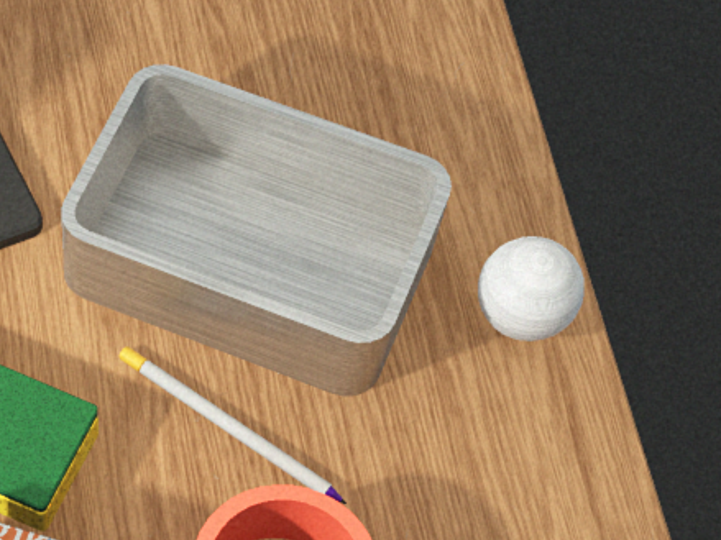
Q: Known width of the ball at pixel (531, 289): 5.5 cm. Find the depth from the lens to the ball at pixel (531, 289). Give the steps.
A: Physical size: about 5.5 cm (as stated)
Opposite edges: (478, 288), (583, 288)
Size in the image = 583 - 478 = 105 px
Focal length: about 1730 px
Depth = focal length * physical size / size in the image = 1730 * 5.5 / 105 = 90.6 cm
